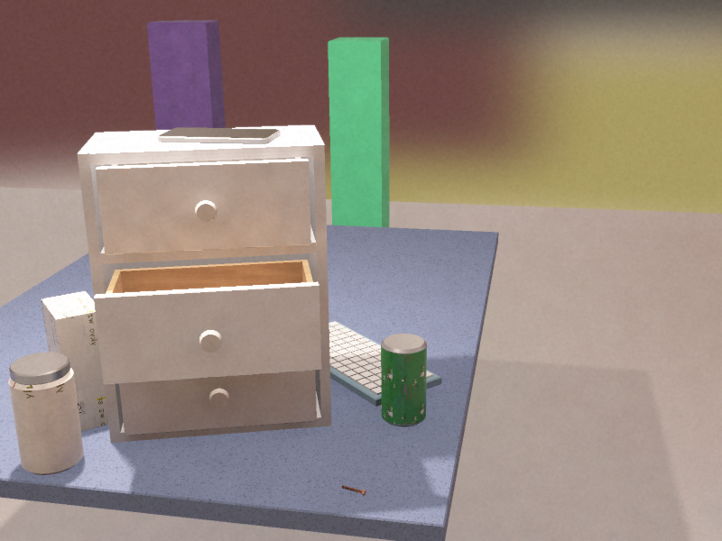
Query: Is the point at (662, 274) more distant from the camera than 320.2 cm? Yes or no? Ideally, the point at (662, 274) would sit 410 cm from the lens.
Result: yes
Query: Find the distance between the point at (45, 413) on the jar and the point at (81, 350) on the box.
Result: approx. 13.2 cm
